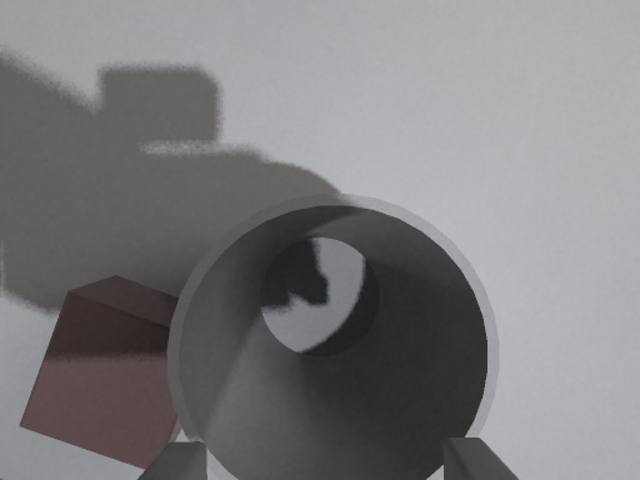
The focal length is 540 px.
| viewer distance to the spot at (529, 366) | 251 mm |
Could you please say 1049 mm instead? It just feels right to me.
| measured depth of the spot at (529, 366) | 251 mm |
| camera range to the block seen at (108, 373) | 191 mm |
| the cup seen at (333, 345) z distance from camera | 243 mm |
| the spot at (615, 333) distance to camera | 251 mm |
